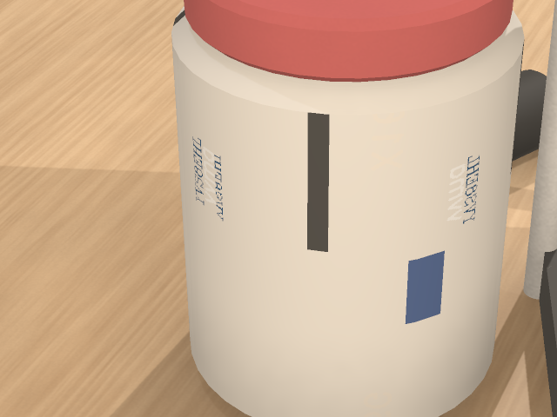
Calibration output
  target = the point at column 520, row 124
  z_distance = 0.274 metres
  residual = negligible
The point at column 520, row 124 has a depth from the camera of 0.274 metres.
